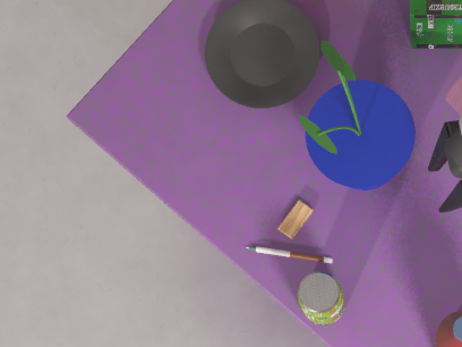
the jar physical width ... 6 centimeters.
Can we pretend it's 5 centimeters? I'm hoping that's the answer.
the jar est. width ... 6 centimeters.
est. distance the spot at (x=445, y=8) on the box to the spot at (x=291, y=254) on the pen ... 41 centimeters.
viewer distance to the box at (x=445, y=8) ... 301 centimeters.
